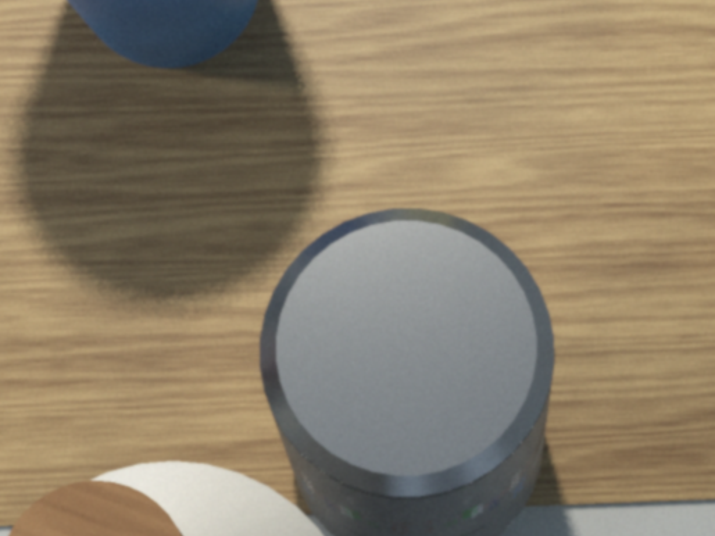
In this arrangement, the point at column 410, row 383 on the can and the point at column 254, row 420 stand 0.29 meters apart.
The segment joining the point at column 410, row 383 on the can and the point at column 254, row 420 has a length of 0.29 meters.
